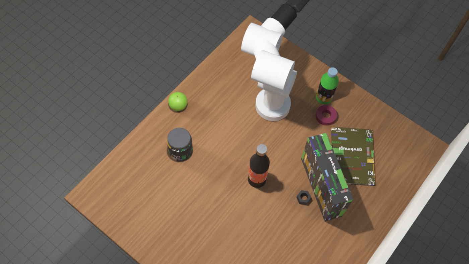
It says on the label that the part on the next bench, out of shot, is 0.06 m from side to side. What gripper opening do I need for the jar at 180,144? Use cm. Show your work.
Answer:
Distance from the camera: about 171.3 cm
Opposite edges: (167, 145), (192, 143)
Apparent size = sqrt((192 - 167)^2 + (145 - 143)^2) = 25 px
Focal length: about 550 px
Physical size = distance from the camera * apparent size / focal length = 171.3 * 25 / 550 = 7.8 cm
